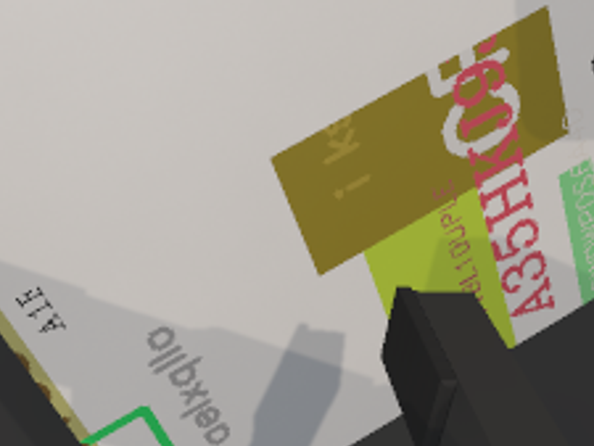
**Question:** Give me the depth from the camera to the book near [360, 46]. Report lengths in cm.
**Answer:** 10.9

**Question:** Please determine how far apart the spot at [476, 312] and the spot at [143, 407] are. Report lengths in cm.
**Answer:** 5.7

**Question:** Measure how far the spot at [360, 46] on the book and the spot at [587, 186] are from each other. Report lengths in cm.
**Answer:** 5.8

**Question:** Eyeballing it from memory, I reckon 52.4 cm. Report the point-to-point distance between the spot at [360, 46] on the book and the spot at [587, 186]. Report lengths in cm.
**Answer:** 5.8

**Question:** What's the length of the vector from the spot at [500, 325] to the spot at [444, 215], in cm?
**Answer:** 3.1

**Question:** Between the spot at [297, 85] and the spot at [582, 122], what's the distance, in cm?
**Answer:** 5.6

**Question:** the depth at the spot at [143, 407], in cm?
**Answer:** 12

